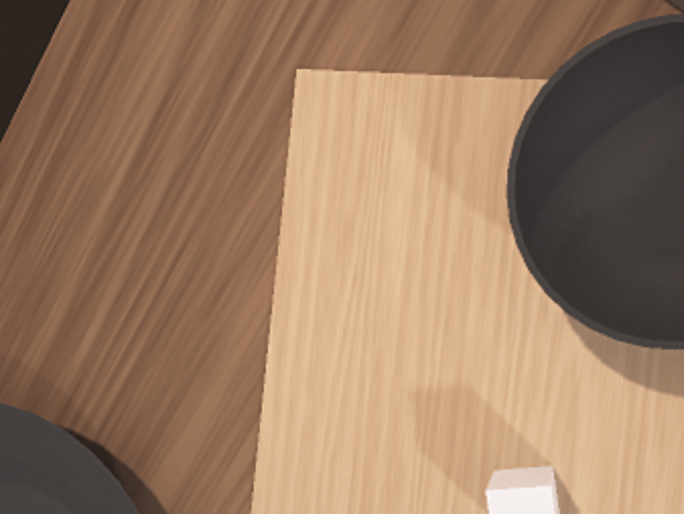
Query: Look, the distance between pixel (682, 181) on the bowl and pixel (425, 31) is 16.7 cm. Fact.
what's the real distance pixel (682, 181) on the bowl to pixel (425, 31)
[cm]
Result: 16.7 centimetres
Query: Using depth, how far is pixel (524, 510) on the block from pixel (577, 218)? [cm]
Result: 15.4 centimetres
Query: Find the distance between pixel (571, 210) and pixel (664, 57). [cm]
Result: 8.3 centimetres
